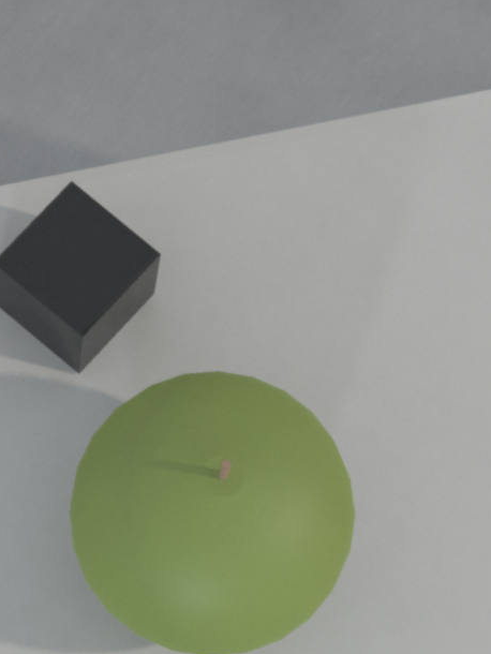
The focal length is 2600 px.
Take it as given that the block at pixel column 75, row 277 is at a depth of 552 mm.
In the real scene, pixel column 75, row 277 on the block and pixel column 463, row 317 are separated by 91 mm, point to point.
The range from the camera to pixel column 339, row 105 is 735 mm.
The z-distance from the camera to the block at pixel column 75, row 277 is 552 mm.
